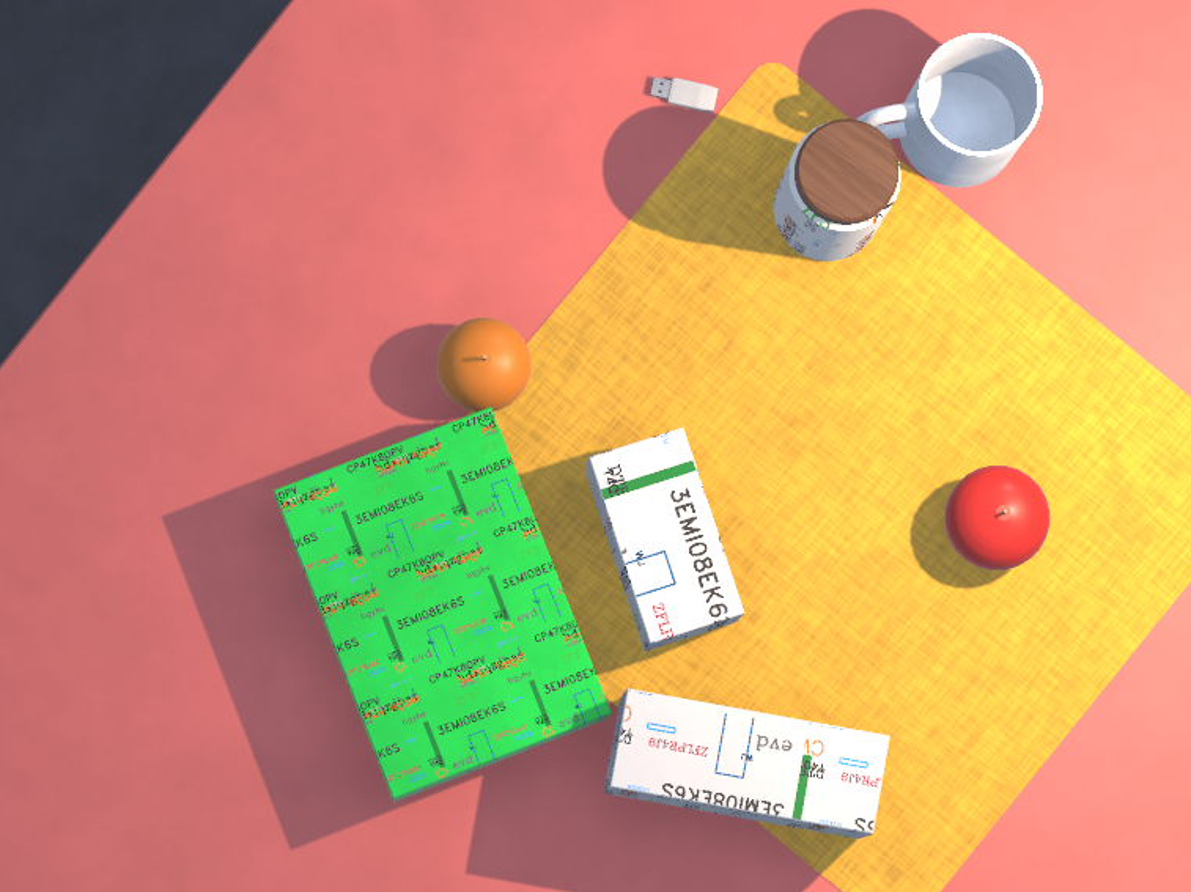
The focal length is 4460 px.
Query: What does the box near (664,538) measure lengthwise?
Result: 13 cm
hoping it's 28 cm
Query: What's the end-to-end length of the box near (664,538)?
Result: 13 cm
